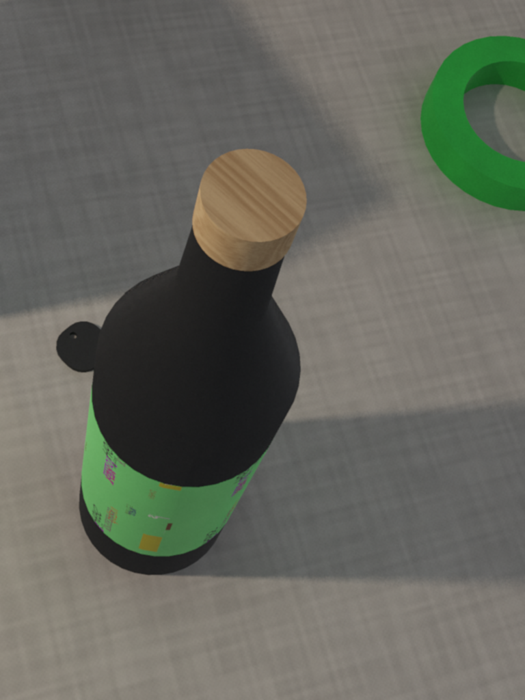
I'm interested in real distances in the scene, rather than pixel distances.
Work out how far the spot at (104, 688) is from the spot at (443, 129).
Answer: 37.8 centimetres
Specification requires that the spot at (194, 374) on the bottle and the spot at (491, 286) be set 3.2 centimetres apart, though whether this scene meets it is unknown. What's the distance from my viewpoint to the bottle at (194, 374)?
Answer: 37.4 centimetres
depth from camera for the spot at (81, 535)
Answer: 56.9 centimetres
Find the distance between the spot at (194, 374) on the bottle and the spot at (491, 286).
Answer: 34.2 centimetres
